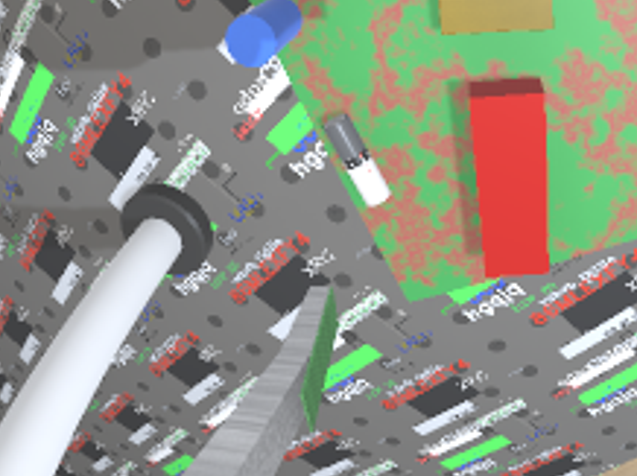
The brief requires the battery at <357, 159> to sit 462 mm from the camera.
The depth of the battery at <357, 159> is 402 mm.
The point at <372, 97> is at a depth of 393 mm.
